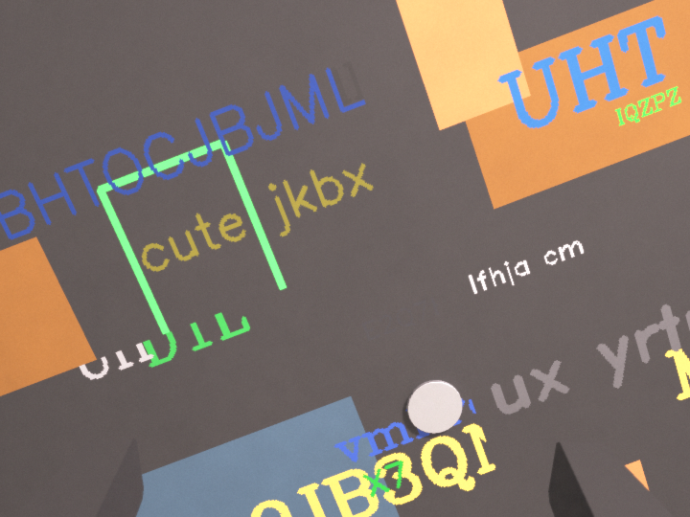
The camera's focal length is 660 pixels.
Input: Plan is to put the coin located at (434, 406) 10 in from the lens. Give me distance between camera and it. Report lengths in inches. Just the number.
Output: 9.6
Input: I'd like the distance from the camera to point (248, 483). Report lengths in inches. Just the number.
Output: 9.8
